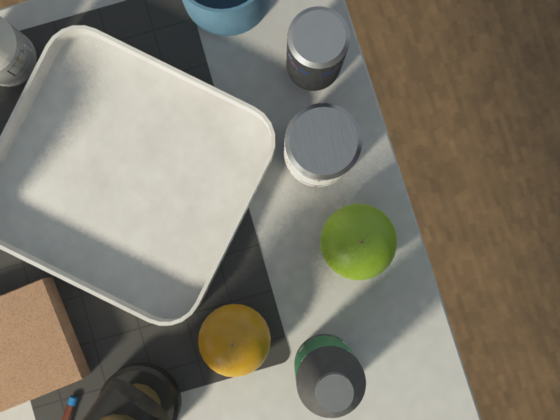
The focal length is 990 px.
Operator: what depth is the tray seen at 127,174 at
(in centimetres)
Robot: 95.2
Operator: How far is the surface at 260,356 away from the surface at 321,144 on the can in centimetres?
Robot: 20.7
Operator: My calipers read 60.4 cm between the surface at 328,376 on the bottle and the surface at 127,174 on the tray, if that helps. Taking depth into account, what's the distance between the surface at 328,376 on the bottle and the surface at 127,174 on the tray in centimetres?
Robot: 60.4
